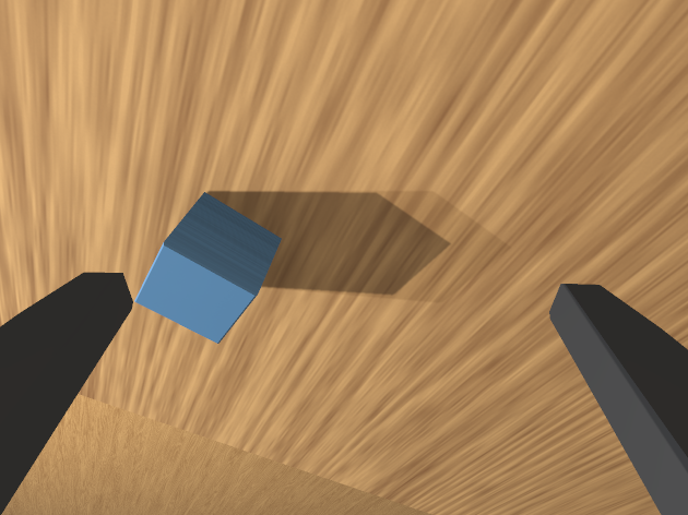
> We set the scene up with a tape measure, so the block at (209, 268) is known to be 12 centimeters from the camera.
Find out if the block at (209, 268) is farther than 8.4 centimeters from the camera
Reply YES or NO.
YES
